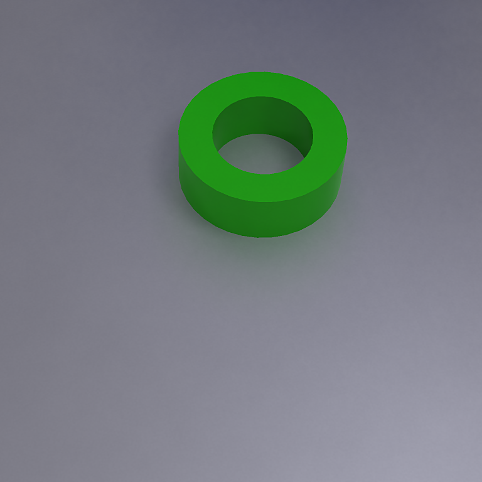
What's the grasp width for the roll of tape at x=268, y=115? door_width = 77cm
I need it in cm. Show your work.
Distance from the camera ≈ 37.5 cm
Edges: (179, 154), (345, 154)
Size in the image = 345 - 179 = 166 px
Focal length ≈ 1200 px
Real size = distance from the camera · size in the image / focal length = 37.5 · 166 / 1200 = 5.2 cm
